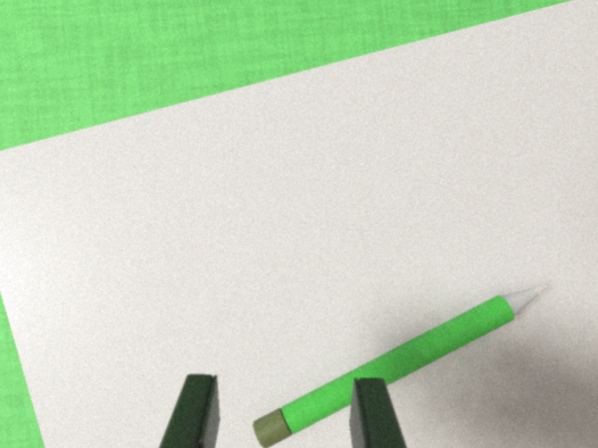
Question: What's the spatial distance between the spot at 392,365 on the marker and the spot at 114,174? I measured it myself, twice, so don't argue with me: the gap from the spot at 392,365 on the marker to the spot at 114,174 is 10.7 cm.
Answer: 10.7 cm

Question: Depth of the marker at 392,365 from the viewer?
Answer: The camera is 14.5 cm from the marker at 392,365.

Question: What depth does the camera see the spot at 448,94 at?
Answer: It's 16.2 cm away.

